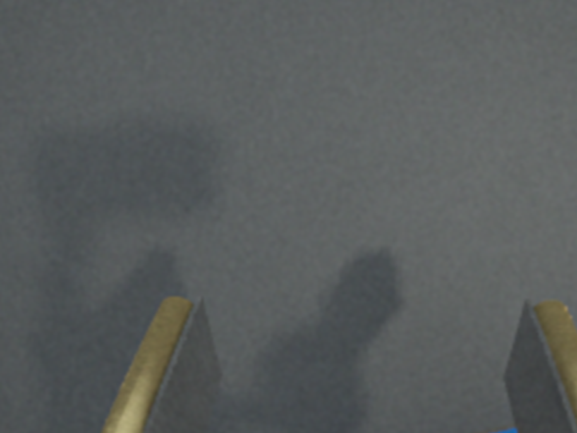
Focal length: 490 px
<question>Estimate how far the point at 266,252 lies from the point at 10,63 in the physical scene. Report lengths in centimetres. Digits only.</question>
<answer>14.1</answer>
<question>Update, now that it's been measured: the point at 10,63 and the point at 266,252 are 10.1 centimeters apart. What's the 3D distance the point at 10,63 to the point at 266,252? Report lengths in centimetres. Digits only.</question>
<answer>10.1</answer>
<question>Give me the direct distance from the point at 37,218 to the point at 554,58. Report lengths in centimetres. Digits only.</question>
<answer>14.9</answer>
